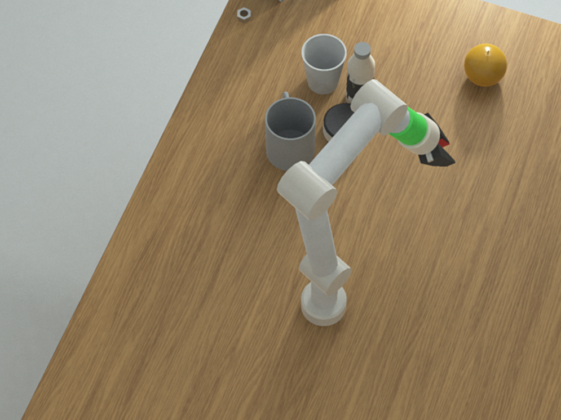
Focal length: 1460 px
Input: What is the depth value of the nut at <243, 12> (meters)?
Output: ~2.88 m
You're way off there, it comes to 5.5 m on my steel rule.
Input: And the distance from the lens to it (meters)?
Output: 5.5 m
